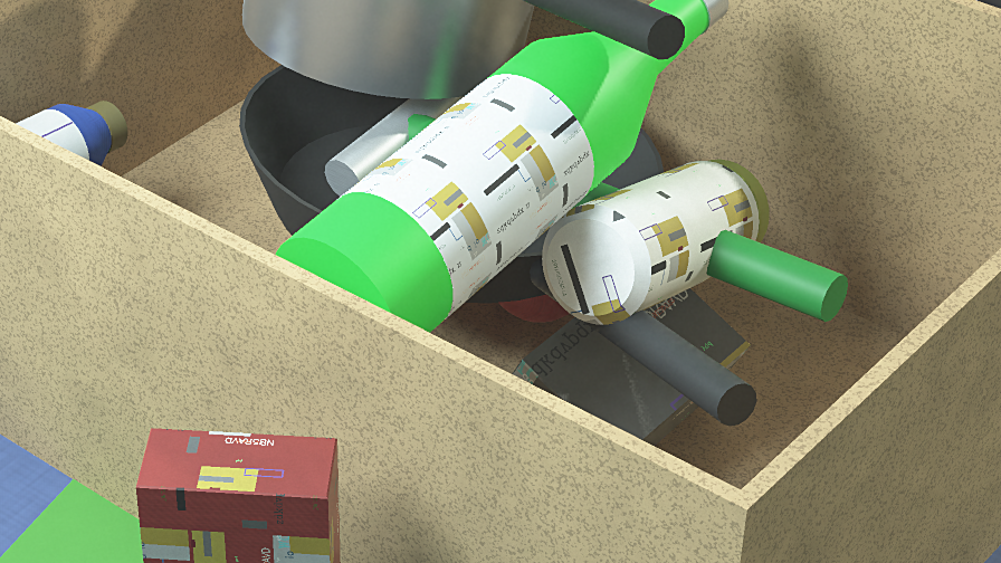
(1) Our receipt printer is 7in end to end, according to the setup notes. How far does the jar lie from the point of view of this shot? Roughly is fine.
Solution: Approximately 43in.
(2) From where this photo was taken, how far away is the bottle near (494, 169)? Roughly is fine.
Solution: Approximately 42in.
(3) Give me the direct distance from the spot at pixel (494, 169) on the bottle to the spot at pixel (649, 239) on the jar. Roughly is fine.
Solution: Approximately 4in.
